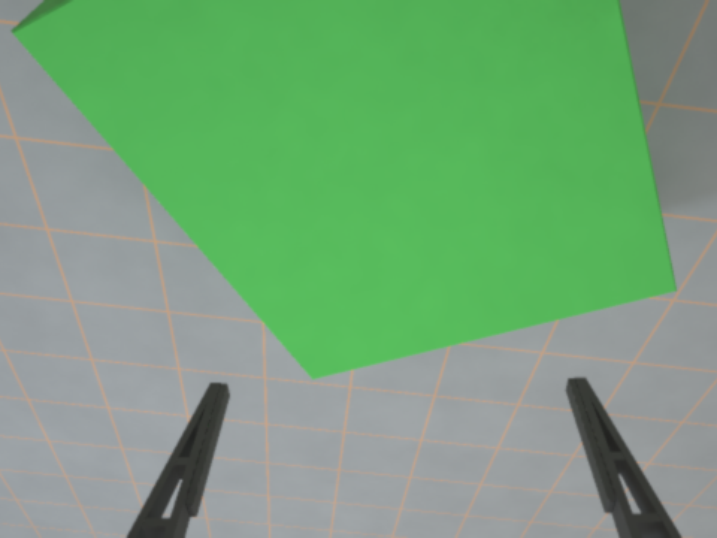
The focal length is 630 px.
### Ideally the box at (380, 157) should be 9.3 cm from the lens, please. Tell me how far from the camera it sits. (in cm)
22.6 cm

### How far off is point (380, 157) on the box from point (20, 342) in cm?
29.8 cm

